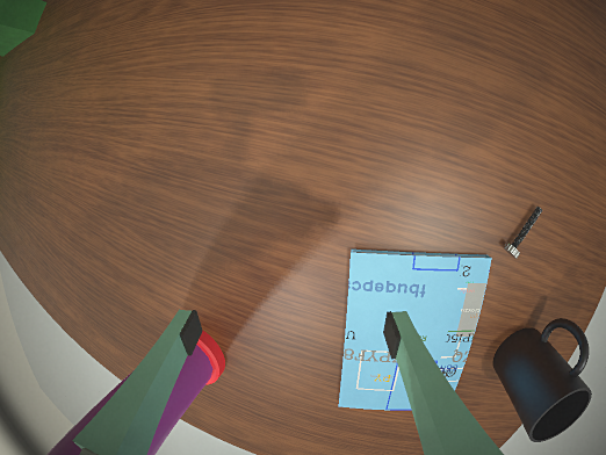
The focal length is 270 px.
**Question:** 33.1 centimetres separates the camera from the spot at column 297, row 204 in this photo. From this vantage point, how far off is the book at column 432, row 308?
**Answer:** 29.9 centimetres.

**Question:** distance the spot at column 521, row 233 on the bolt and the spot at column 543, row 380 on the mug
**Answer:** 18.4 centimetres.

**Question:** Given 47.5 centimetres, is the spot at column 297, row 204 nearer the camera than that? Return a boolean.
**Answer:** True

